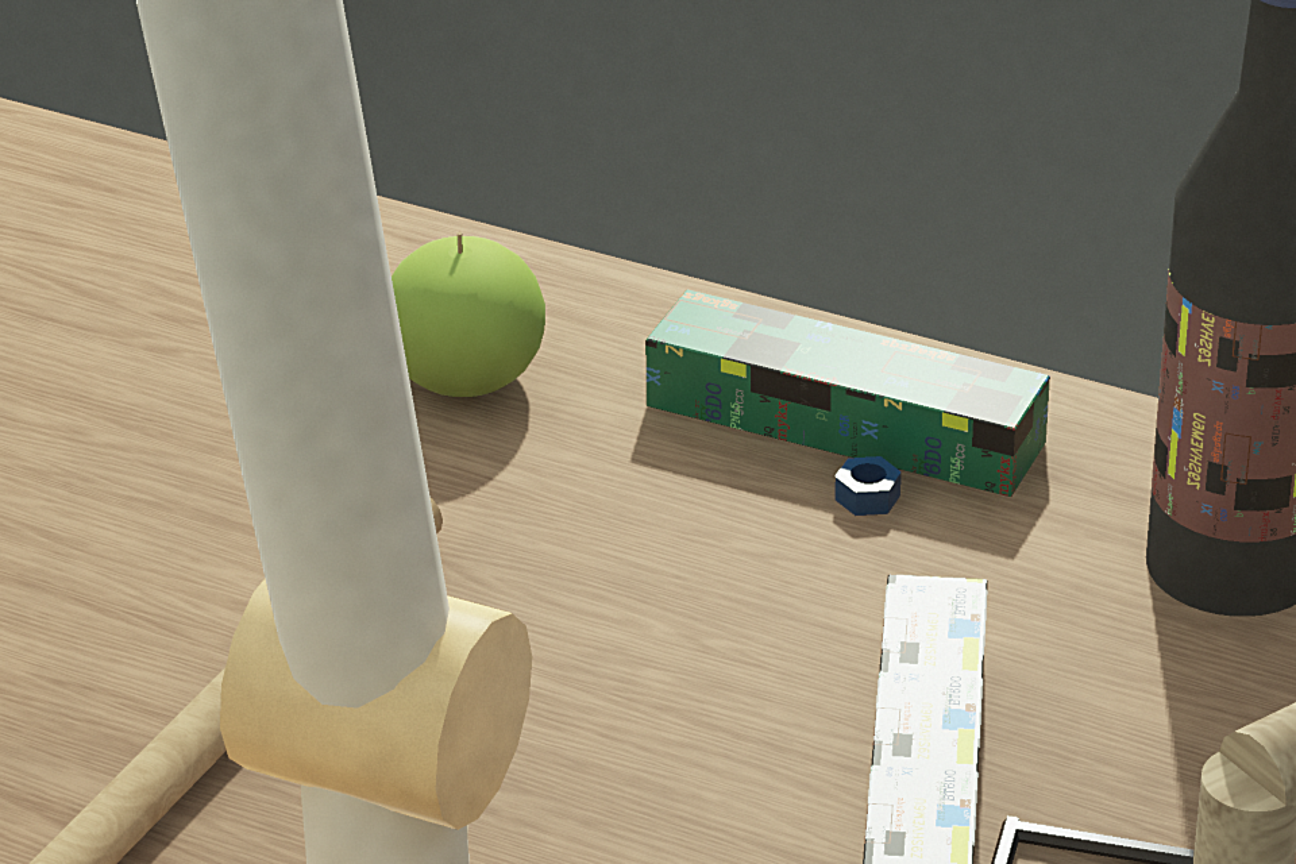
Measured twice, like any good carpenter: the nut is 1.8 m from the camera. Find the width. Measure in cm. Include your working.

Distance: about 180.0 cm (as stated)
Edges: (836, 486), (899, 486)
Size in the image = 899 - 836 = 63 px
Focal length: about 3890 px
Real size = distance * size in the image / focal length = 180.0 * 63 / 3890 = 2.9 cm
